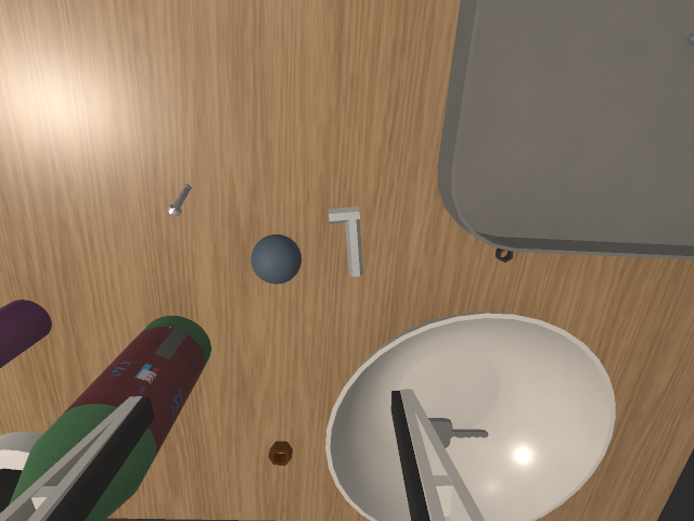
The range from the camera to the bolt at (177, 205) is 21.9 cm.
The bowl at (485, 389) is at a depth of 27.4 cm.
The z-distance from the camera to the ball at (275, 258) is 20.7 cm.
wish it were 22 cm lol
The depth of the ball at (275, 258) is 20.7 cm.
